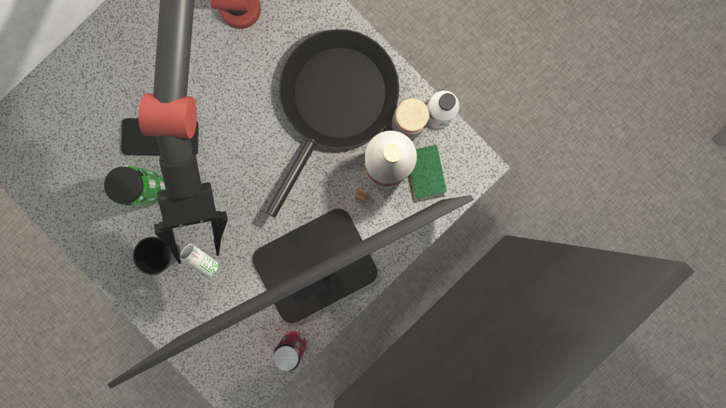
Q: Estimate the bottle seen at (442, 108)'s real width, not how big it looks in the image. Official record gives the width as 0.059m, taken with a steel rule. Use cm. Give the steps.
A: True span = 5.9 cm (as stated)
So the width is 5.9 cm.
